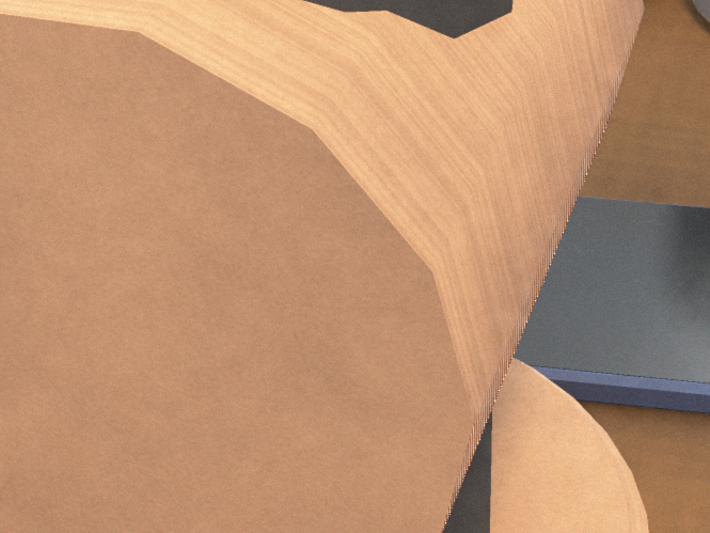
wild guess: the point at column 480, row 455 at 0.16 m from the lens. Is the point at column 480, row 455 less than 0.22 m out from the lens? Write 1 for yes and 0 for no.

0

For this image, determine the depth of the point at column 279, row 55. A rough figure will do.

0.24 m

